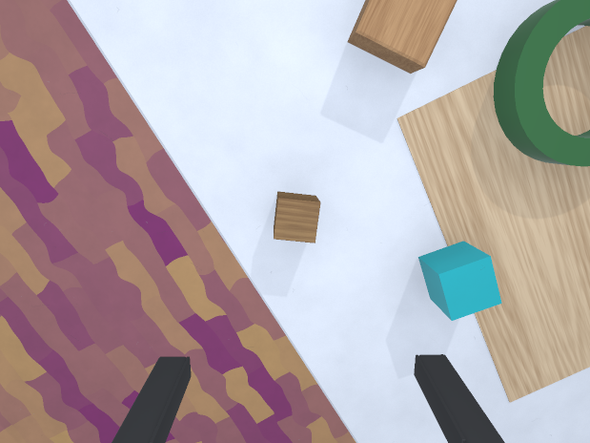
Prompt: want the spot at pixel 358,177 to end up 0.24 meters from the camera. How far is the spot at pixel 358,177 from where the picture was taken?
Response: 0.279 meters, roughly.

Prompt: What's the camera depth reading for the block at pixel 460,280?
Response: Roughly 0.261 meters.

